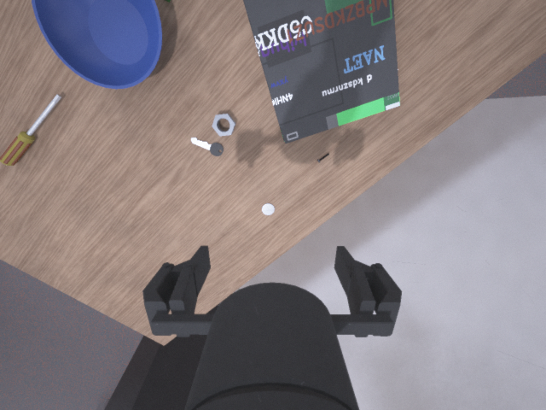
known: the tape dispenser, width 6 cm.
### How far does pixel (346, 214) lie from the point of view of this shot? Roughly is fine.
58 cm

